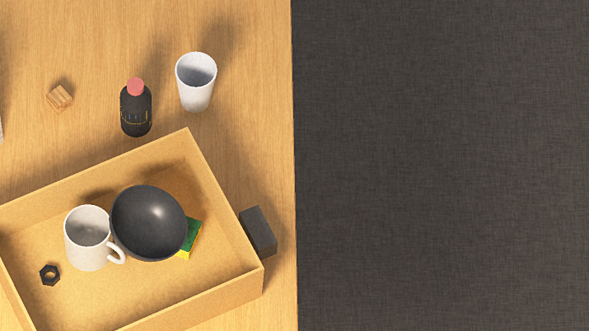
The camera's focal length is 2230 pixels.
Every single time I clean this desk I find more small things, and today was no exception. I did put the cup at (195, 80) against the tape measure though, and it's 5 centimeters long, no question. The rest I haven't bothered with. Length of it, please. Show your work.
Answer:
Physical size ~ 5.0 cm (your figure)
So the length is 5.0 cm.
